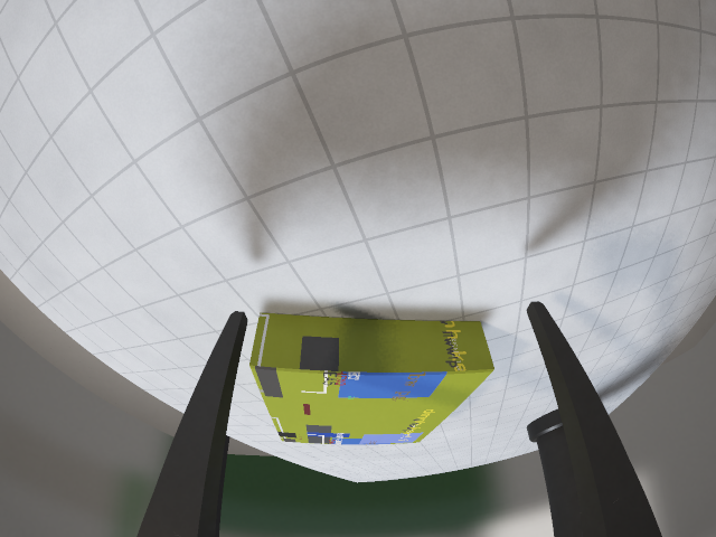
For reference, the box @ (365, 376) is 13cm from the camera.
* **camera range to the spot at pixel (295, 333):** 13.9cm
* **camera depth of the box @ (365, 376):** 13cm
